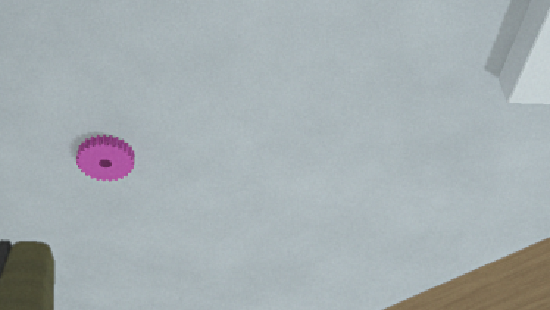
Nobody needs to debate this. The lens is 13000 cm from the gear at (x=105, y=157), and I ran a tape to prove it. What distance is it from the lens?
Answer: About 47.4 cm, going by the photo. Is 13000 cm a typo?
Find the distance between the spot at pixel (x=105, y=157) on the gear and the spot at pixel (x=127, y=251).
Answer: 11.3 cm.
